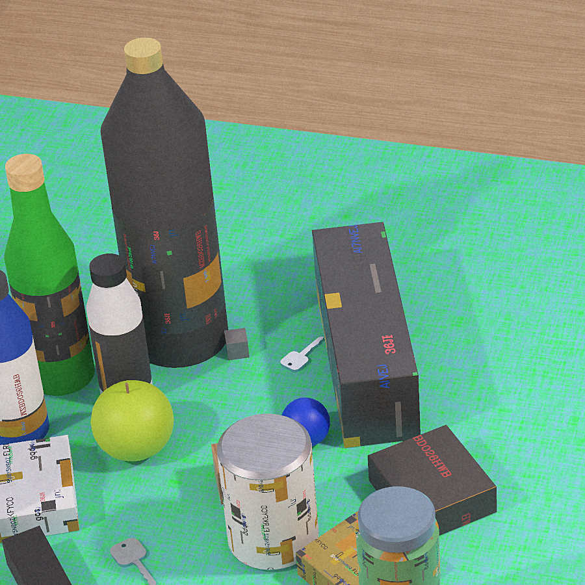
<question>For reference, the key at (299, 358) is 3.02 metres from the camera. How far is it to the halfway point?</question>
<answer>1.51 metres</answer>
